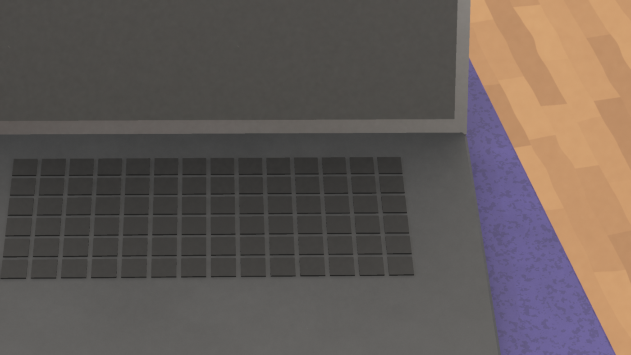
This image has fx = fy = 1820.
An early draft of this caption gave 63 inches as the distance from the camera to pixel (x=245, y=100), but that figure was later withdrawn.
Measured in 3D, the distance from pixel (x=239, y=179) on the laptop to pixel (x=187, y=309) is 4.8 inches.
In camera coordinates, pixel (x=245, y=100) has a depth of 49.4 inches.
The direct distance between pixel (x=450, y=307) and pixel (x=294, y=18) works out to 9.3 inches.
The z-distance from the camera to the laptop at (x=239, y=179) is 48.2 inches.
